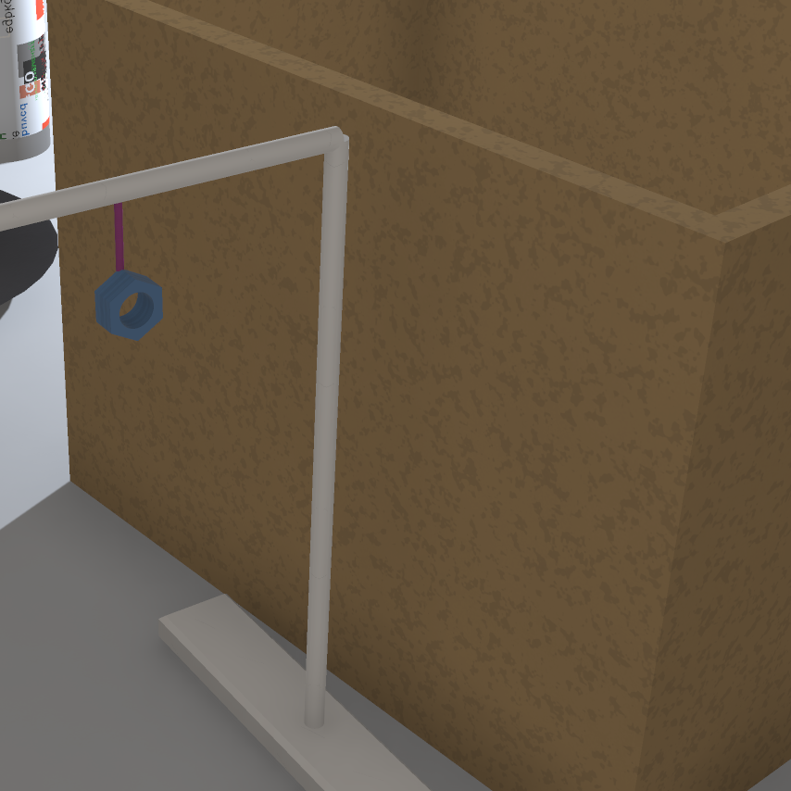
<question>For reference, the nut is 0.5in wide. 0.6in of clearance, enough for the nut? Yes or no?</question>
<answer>Yes.</answer>
